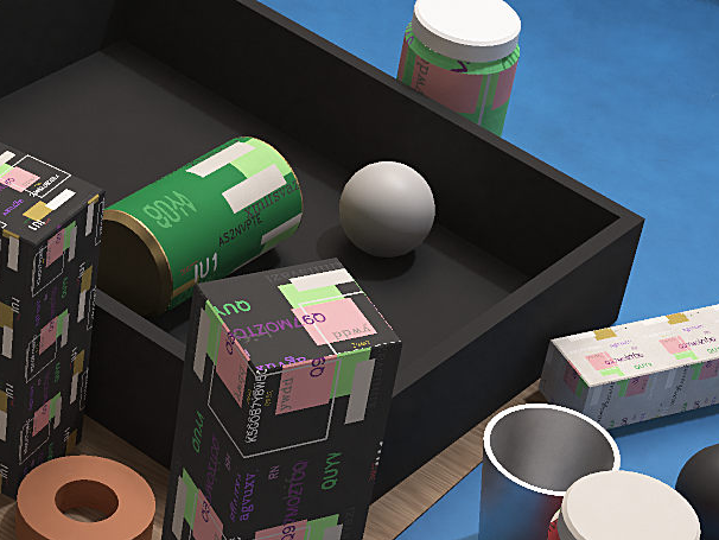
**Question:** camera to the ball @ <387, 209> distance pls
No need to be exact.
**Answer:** 140 cm.

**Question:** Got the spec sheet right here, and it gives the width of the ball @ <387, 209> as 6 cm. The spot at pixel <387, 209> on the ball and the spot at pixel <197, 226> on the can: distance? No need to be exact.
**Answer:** 13 cm.

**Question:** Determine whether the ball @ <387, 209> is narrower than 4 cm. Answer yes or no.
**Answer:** No.

